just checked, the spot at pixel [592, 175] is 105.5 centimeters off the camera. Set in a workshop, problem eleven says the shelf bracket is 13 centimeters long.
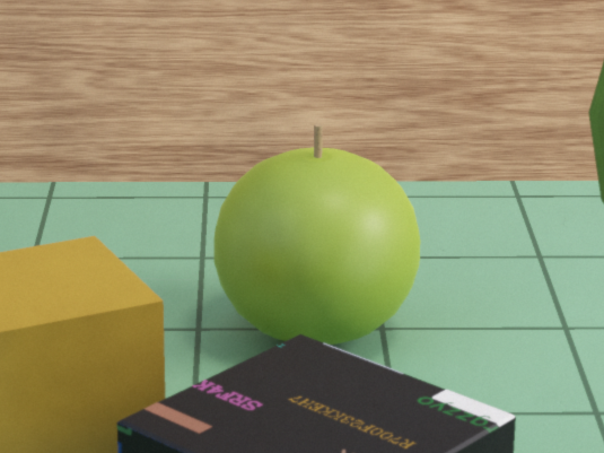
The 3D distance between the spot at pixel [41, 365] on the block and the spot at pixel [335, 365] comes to 7.6 centimeters.
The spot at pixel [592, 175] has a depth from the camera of 105.5 centimeters.
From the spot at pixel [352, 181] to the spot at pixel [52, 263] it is 9.9 centimeters.
